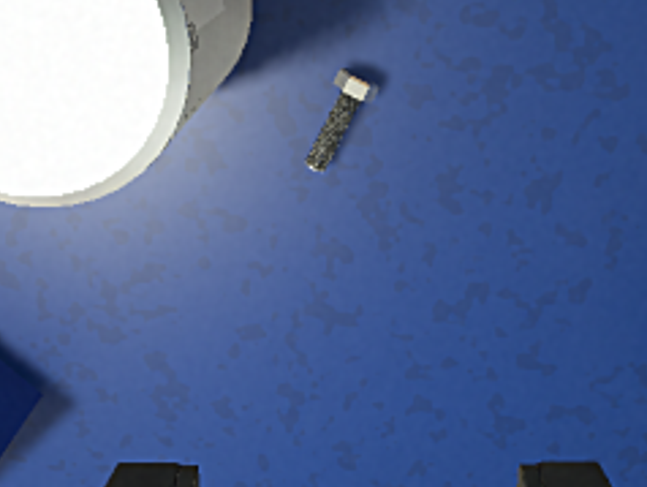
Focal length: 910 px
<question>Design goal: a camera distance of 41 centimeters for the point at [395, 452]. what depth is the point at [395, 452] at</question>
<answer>~36.2 centimeters.</answer>
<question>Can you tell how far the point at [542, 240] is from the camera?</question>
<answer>~32.6 centimeters.</answer>
